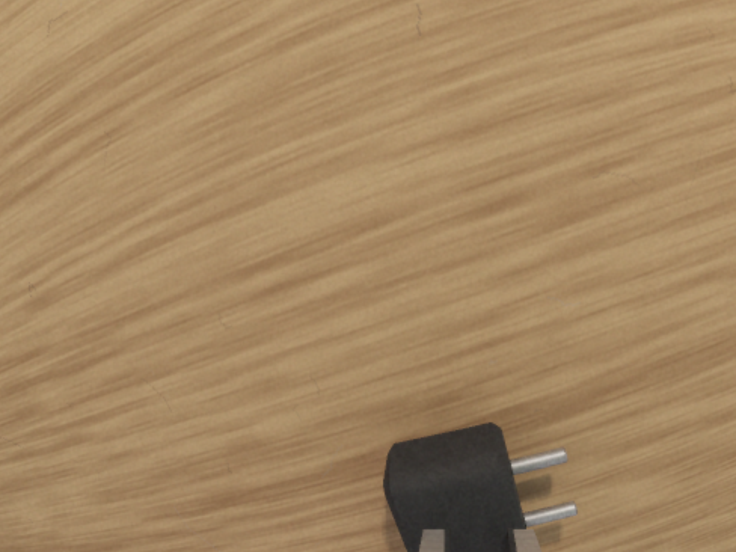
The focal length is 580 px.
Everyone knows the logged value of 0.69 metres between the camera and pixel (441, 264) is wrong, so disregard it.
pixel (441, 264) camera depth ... 0.143 metres
